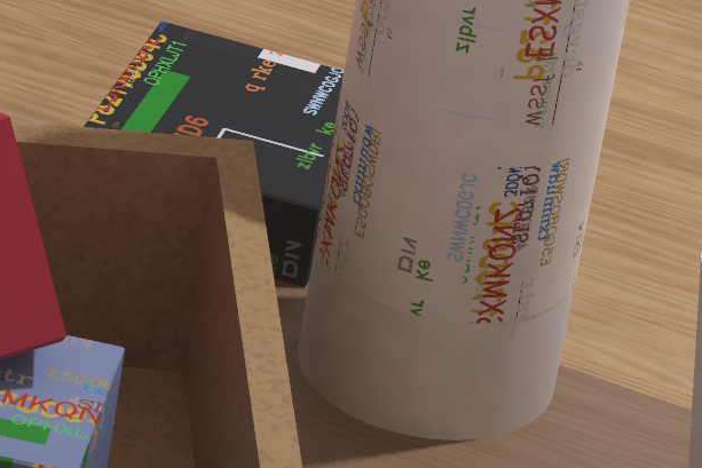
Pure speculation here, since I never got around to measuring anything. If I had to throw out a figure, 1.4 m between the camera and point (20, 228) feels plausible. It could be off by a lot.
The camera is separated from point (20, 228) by 1.6 m.
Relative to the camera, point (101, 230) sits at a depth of 1.7 m.
